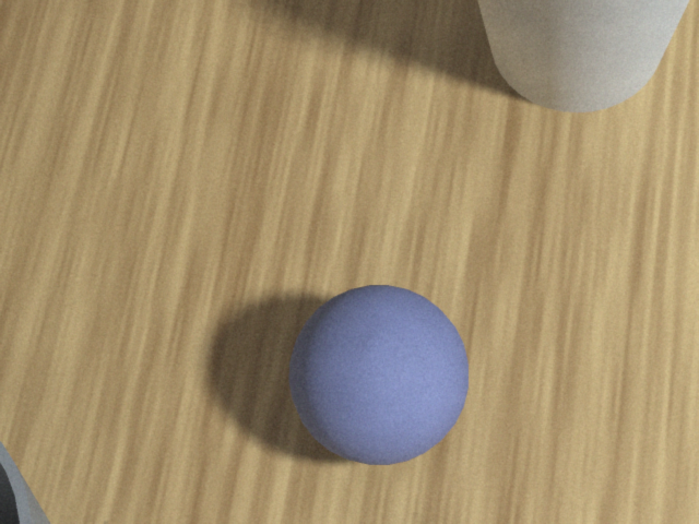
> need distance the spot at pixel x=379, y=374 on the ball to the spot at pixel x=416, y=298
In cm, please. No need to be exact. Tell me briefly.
Looks like 3 centimetres.
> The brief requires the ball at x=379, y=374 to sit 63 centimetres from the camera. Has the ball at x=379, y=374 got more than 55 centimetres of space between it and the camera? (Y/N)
N
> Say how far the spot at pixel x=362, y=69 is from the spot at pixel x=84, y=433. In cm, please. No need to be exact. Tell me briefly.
It comes to 17 centimetres.
